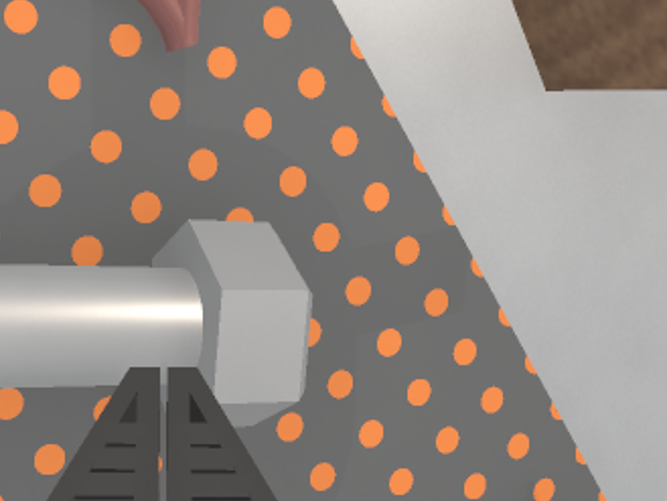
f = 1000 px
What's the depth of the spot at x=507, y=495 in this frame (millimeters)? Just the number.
230

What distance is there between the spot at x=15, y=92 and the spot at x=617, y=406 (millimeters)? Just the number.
157

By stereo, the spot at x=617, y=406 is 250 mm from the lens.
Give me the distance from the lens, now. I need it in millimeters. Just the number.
250

